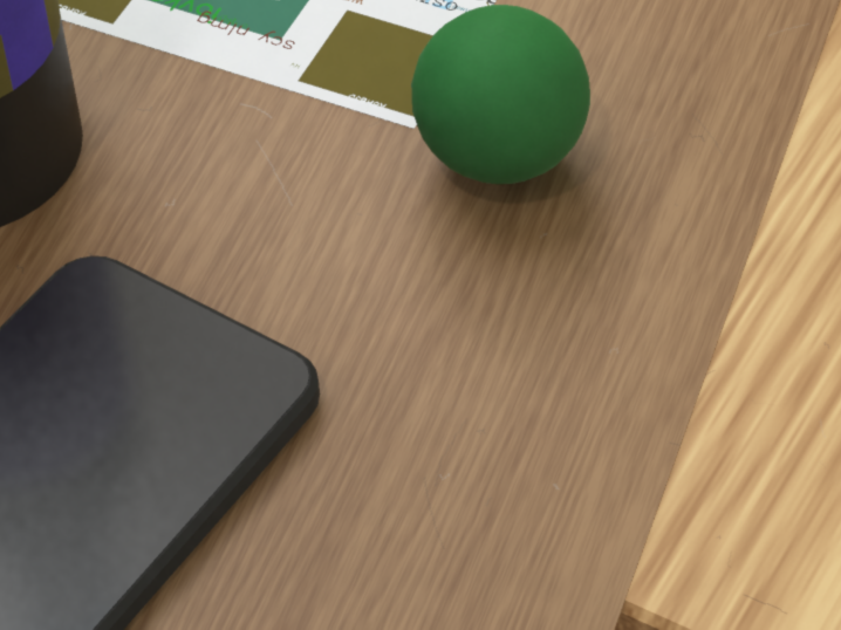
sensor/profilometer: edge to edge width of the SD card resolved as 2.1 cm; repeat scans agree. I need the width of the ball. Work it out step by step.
Distance from the camera ≈ 62.5 cm
Opposite edges: (411, 94), (589, 94)
Apparent span = 589 − 411 = 178 px
Focal length ≈ 2660 px
Actual span = distance from the camera × apparent span / focal length = 62.5 × 178 / 2660 = 4.2 cm
